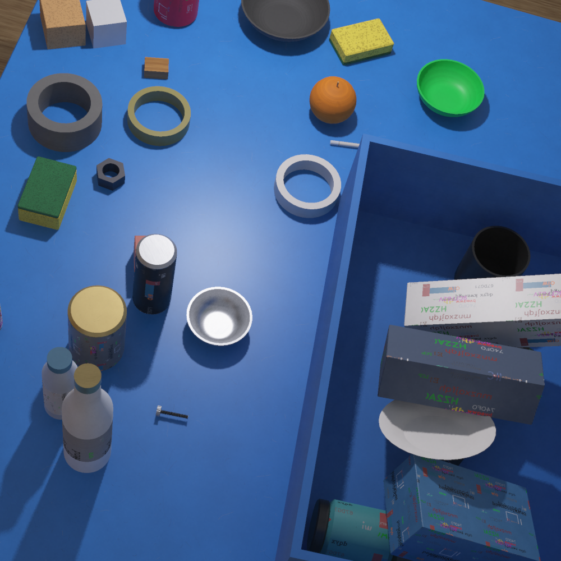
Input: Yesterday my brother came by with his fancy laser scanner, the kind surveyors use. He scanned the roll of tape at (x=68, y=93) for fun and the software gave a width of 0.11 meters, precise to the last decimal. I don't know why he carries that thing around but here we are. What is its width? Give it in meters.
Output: 0.11 metres
